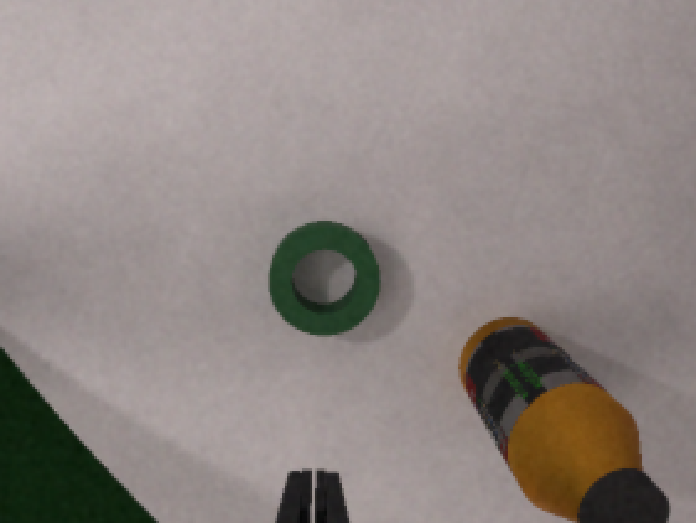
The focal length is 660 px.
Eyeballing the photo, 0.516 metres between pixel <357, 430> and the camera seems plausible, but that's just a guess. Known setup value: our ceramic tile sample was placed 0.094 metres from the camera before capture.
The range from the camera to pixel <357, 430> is 0.355 metres.
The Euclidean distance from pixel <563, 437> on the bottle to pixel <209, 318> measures 0.19 metres.
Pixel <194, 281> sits 0.332 metres from the camera.
